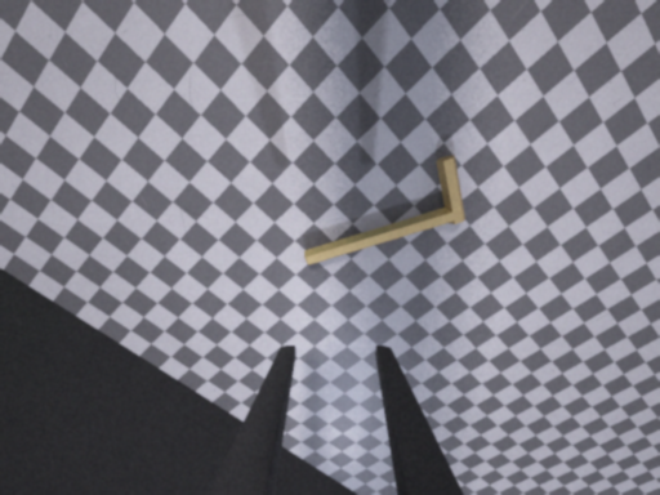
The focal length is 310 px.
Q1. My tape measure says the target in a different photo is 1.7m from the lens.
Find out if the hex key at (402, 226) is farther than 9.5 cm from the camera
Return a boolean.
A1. True

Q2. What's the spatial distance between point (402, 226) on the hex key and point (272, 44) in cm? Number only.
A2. 9.5

